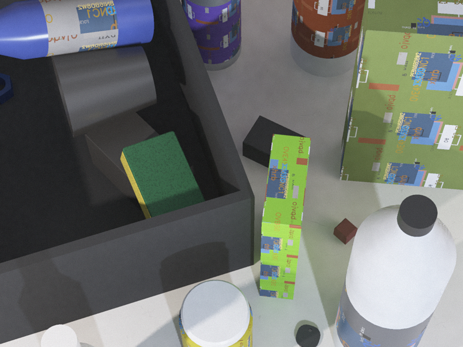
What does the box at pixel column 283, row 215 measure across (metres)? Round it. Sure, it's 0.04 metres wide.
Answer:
0.04
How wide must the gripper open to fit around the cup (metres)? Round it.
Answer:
0.11
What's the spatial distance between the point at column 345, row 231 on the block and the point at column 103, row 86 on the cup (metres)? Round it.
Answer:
0.34
